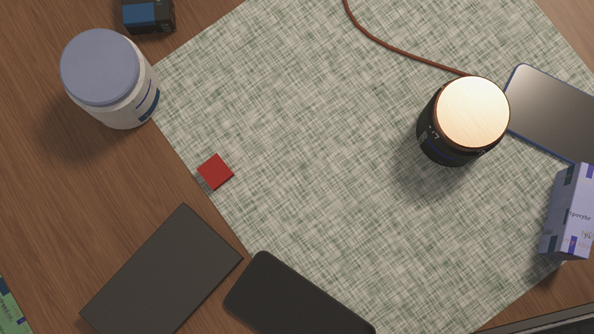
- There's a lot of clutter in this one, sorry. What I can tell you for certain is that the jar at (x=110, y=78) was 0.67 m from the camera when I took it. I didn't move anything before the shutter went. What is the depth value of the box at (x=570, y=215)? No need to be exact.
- Roughly 0.69 m.
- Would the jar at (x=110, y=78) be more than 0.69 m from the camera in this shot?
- No.
